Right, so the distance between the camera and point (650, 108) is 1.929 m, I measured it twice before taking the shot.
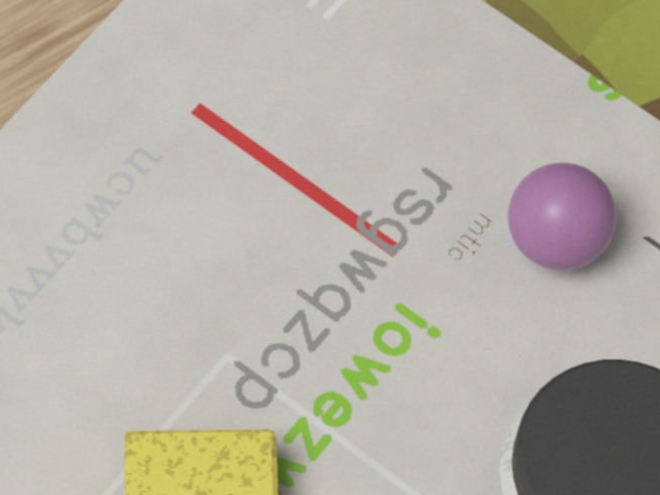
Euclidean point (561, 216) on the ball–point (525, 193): 0.019 m
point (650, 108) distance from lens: 1.929 m
